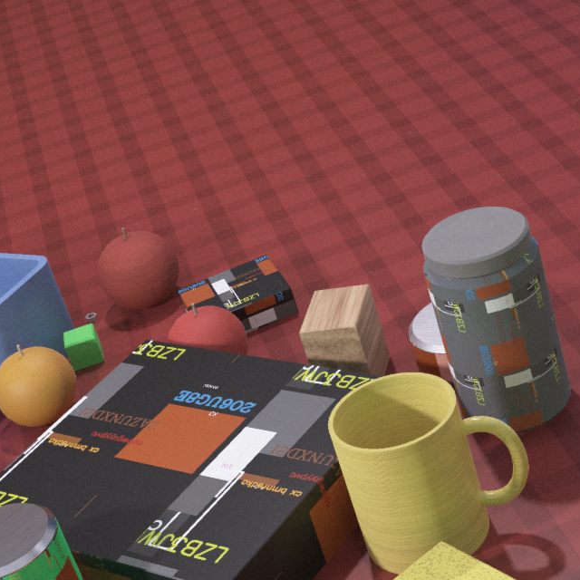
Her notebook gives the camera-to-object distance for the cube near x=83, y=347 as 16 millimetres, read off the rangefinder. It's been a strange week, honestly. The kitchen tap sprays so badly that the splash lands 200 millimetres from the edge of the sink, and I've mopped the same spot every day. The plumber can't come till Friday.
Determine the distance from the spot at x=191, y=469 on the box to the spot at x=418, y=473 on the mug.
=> Just about 187 millimetres.
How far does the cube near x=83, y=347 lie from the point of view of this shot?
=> 16 millimetres can't be right. It looks like about 1377 millimetres.
